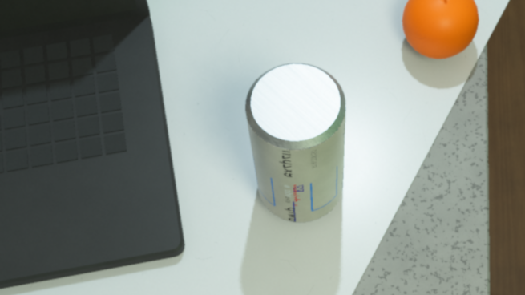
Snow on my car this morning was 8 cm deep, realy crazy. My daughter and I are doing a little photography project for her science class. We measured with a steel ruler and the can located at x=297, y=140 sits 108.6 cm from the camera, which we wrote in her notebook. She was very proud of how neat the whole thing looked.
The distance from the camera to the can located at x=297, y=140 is 108.6 cm.
